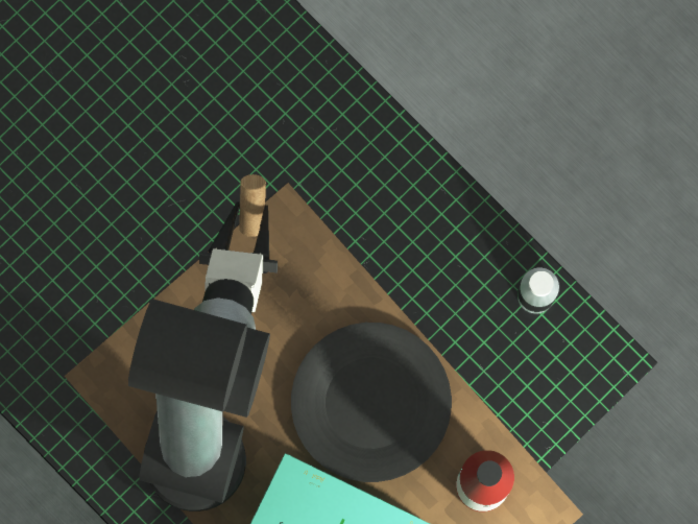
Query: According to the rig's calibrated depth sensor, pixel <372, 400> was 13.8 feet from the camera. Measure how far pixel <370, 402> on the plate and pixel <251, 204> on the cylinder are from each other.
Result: about 1.3 feet
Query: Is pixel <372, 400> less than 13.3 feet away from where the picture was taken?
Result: no
